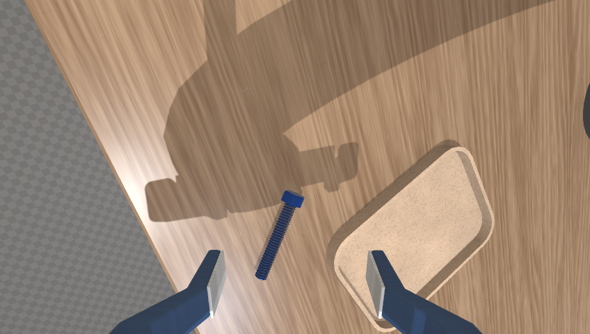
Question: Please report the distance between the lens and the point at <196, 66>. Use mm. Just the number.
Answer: 155

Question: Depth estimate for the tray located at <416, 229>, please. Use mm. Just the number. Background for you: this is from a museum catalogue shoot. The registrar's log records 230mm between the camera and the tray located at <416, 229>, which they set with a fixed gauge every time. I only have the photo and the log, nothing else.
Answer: 230

